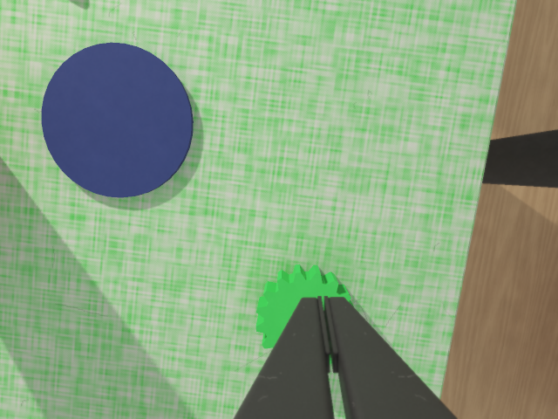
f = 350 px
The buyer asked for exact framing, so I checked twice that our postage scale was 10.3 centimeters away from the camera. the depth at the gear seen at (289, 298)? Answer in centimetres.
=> 20.2
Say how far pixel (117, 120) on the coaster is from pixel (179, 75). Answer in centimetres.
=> 4.5
